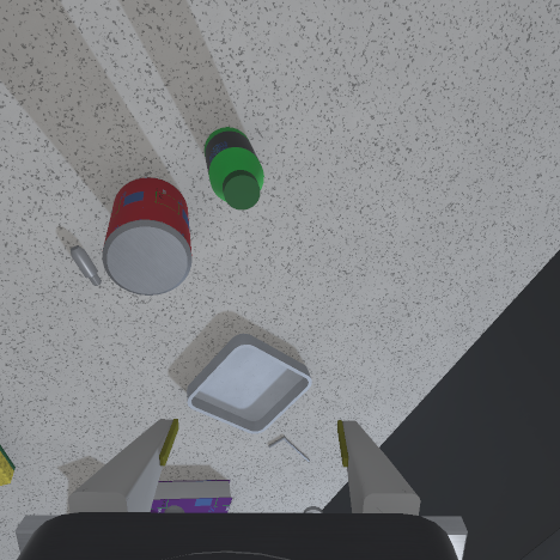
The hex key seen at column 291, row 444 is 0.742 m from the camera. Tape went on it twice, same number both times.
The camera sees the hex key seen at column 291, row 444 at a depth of 0.742 m.
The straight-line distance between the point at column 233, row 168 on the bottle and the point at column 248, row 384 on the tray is 0.35 m.
